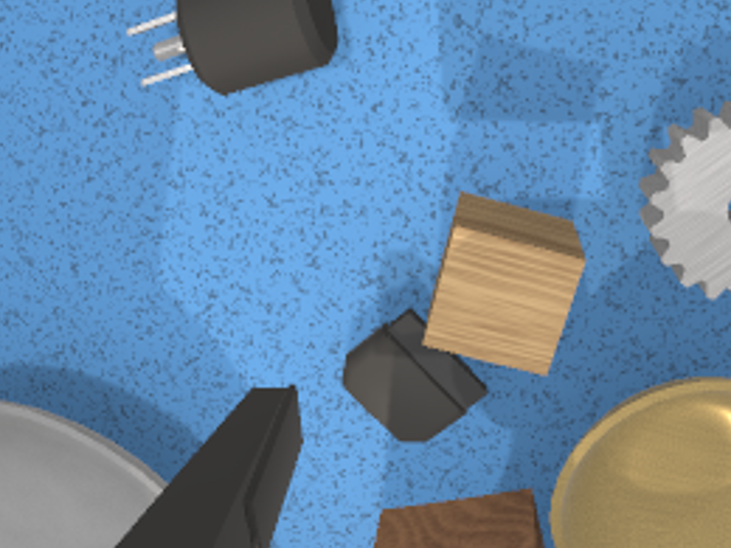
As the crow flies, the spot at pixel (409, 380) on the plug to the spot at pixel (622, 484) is 7.4 cm.
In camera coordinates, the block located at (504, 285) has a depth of 17.9 cm.
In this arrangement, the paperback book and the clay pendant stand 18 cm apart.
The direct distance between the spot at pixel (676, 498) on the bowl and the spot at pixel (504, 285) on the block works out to 10.2 cm.
